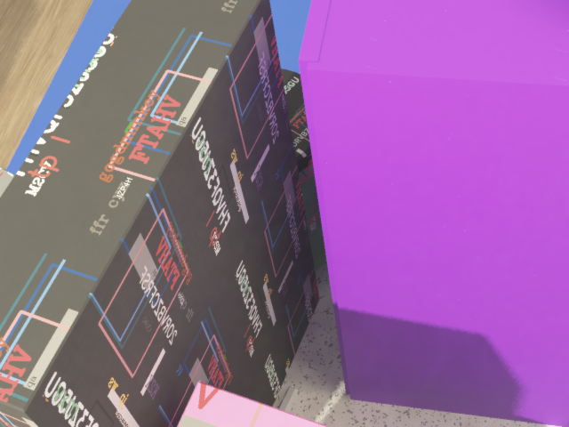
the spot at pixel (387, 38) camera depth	33.5 cm
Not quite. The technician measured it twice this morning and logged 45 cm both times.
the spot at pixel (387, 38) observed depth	45 cm
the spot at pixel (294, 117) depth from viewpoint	75 cm
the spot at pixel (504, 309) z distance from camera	61.5 cm
